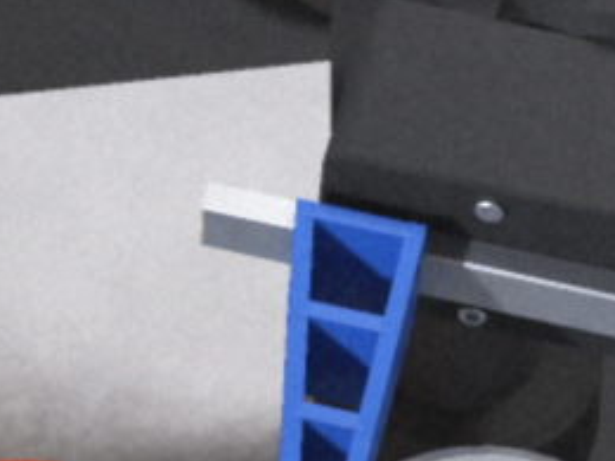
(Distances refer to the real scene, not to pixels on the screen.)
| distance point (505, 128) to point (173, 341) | 51 centimetres. |
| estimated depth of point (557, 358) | 111 centimetres. |
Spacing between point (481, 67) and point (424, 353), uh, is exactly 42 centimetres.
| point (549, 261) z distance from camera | 66.1 centimetres. |
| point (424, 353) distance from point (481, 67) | 42 centimetres. |
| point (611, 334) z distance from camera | 66.6 centimetres. |
